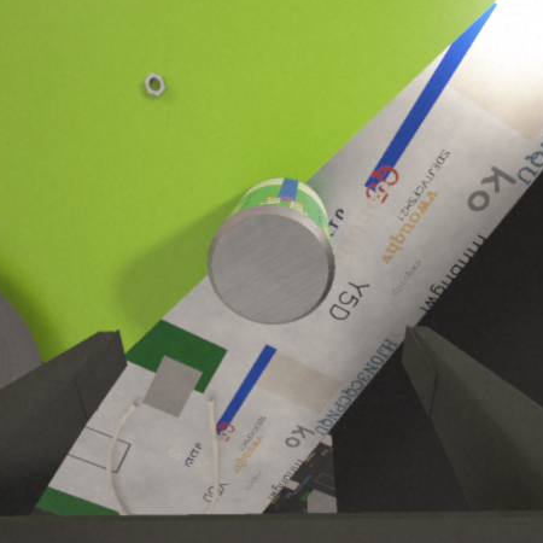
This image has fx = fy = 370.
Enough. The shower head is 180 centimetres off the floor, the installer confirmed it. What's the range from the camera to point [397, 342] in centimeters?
34.2 centimetres.
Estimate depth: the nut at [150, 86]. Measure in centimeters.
27.5 centimetres.
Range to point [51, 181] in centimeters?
31.5 centimetres.
